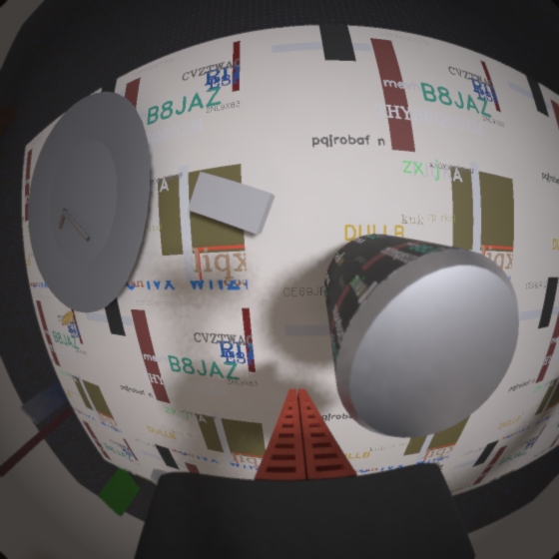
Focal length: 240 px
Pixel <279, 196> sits 16.3 centimeters from the camera.
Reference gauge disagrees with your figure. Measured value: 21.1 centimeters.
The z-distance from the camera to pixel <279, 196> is 21.1 centimeters.
